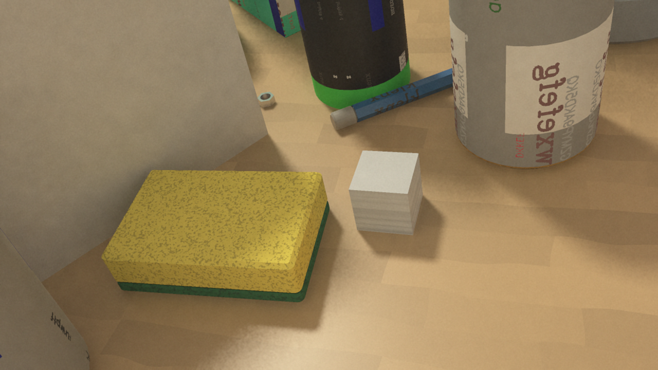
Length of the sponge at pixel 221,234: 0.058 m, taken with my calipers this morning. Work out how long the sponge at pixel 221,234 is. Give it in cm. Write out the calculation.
Physical size = 5.8 cm (given)
So the length is 5.8 cm.
